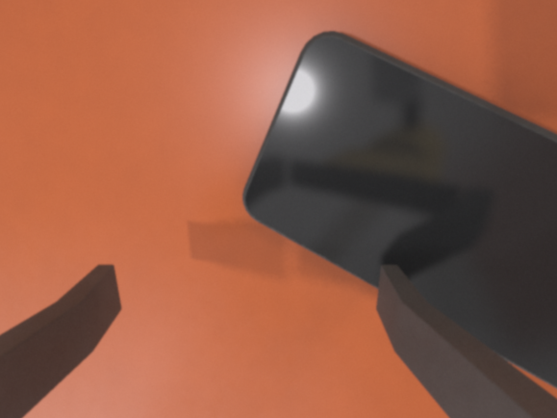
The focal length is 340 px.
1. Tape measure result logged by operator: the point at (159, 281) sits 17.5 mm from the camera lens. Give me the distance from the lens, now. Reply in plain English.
I think there's been a mix-up: it looks like 17.5 centimeters, not 17.5 mm.
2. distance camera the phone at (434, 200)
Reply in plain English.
About 11.3 centimeters from the camera.
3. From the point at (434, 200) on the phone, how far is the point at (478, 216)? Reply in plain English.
It's about 1.4 centimeters.
